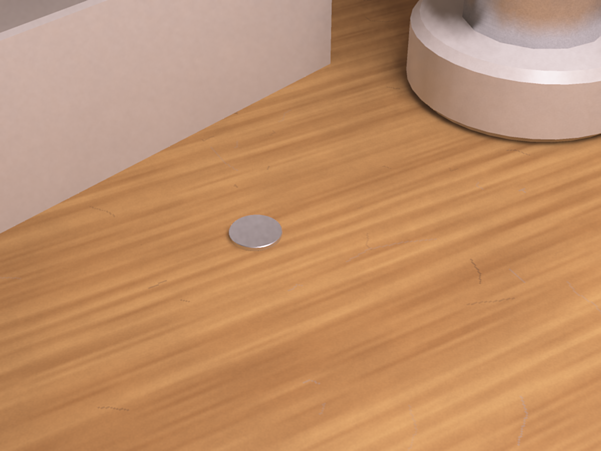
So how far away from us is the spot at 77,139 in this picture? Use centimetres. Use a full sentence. Measured from the camera, the spot at 77,139 is 36.2 centimetres away.
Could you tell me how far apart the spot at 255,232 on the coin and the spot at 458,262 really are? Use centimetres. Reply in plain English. Straight-line distance, the spot at 255,232 on the coin to the spot at 458,262: 7.7 centimetres.
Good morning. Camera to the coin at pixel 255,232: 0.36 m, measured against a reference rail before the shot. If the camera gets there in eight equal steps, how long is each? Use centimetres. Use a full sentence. That comes to 4.5 centimetres.
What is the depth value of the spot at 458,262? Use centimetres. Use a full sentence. The distance between the lens and the spot at 458,262 is 34.9 centimetres.
